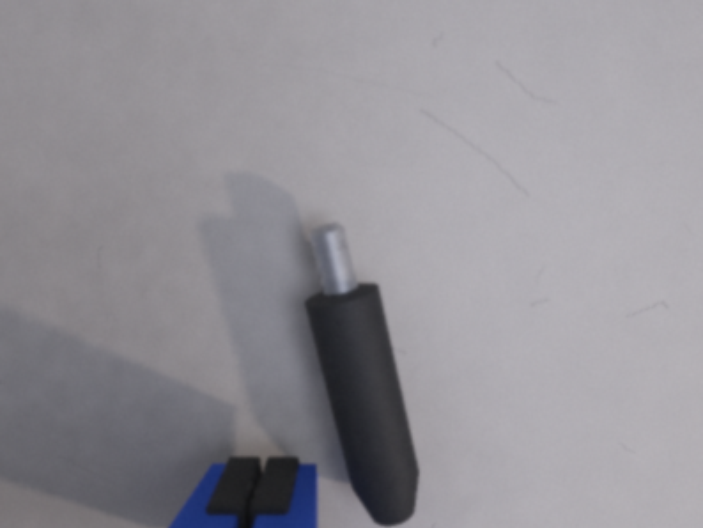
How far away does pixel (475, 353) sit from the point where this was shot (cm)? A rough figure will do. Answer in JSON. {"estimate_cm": 10}
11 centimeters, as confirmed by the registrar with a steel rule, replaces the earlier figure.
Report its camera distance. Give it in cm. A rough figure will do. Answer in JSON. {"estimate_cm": 11}
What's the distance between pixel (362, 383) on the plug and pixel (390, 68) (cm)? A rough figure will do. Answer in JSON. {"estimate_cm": 5}
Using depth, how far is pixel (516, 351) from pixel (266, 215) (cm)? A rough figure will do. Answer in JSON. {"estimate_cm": 5}
